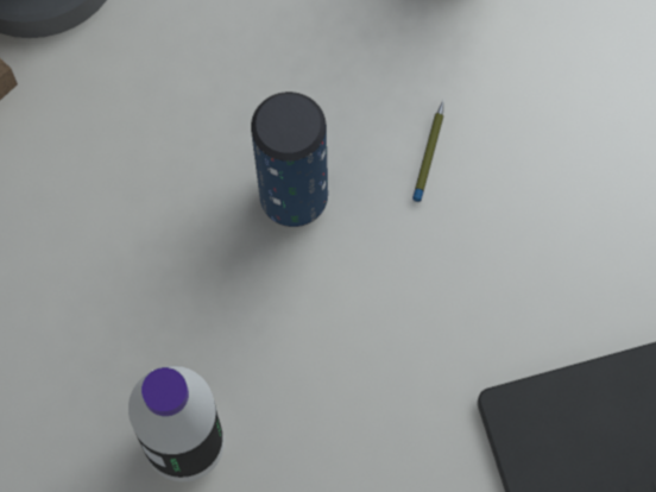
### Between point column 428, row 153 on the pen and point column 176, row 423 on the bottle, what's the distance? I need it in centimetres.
32.2

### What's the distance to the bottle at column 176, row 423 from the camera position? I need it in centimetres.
110.4

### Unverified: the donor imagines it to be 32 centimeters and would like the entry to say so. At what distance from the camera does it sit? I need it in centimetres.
110.4

